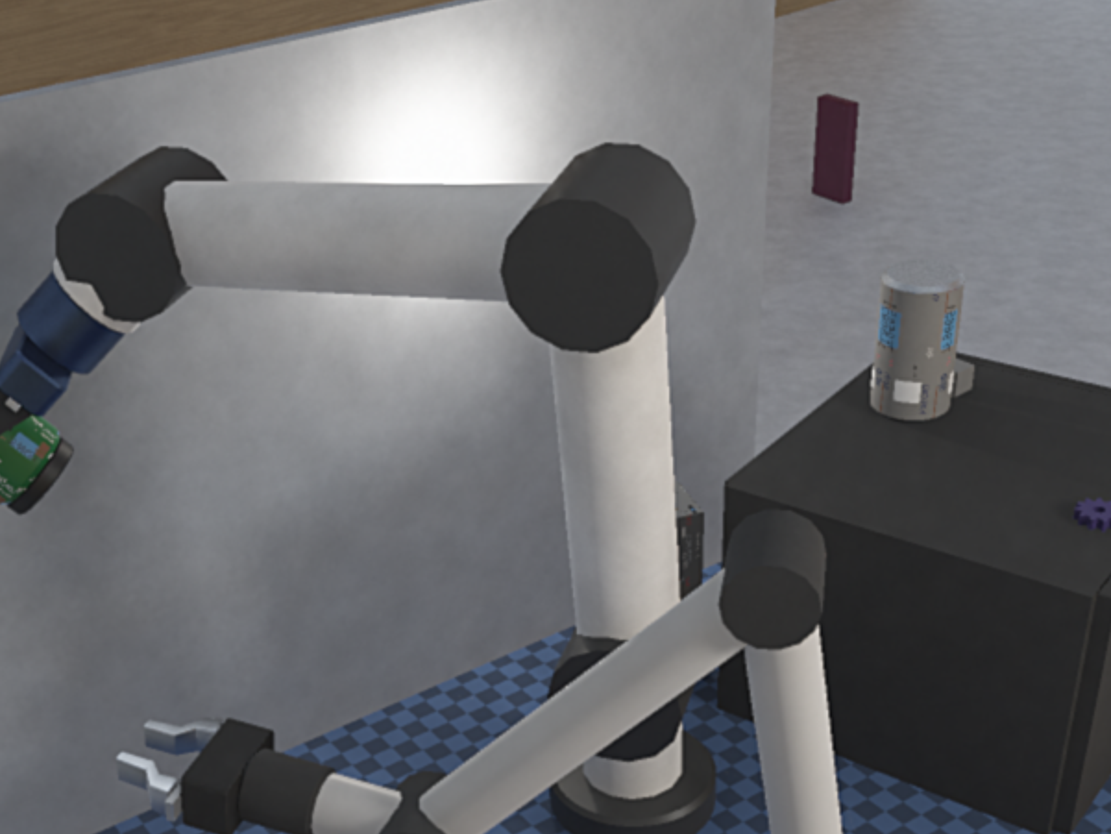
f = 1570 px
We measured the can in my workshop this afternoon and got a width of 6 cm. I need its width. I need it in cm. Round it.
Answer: 6 cm
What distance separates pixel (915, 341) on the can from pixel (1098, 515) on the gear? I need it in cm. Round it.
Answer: roughly 20 cm
